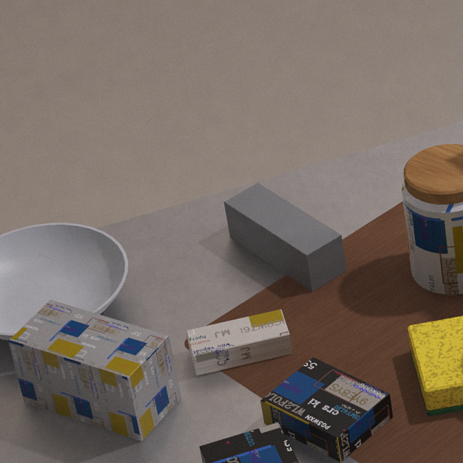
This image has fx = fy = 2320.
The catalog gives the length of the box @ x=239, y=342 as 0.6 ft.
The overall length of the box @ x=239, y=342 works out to 0.6 ft.
